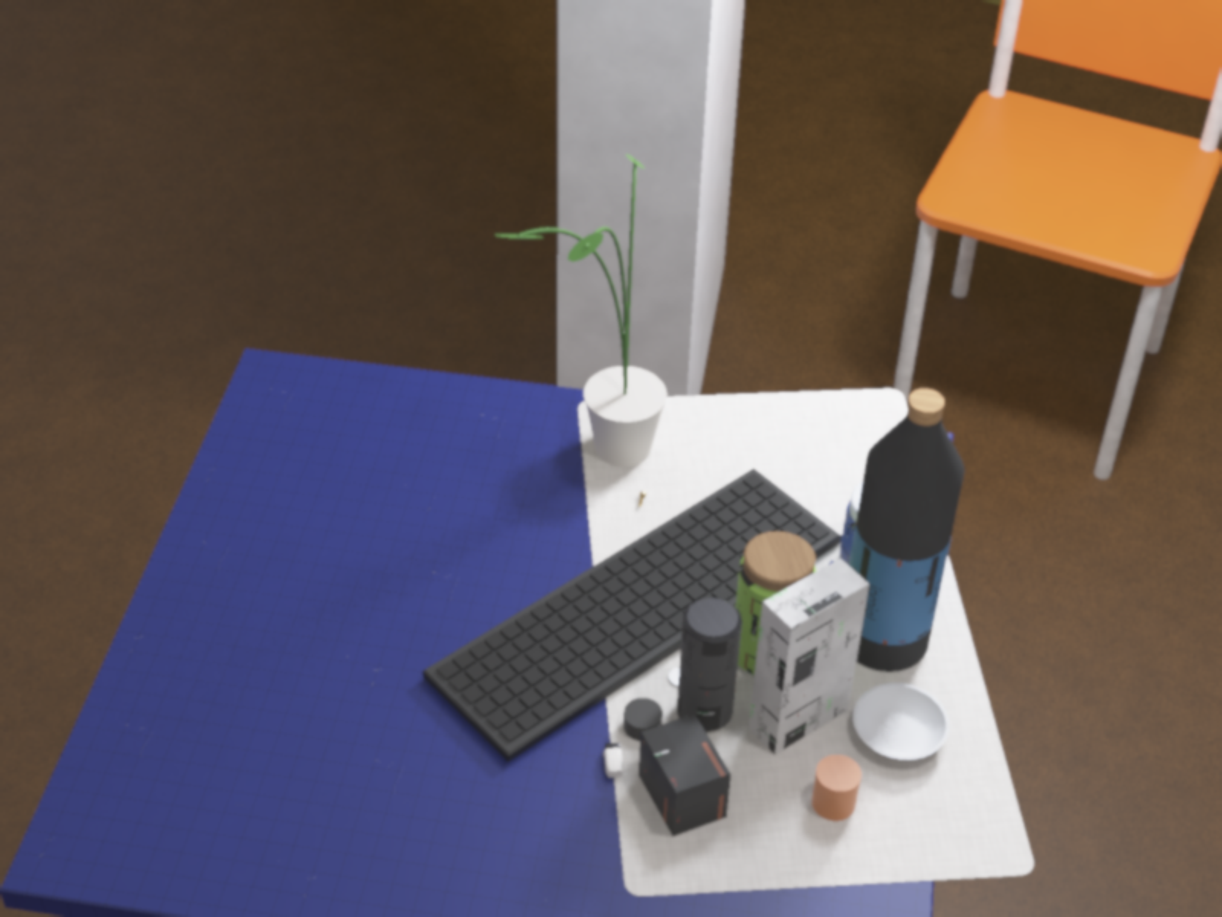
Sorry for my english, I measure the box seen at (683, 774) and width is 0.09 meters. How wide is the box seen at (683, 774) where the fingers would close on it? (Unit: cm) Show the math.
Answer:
Real size = 9.0 cm (from the question)
Answer: 9.0 cm
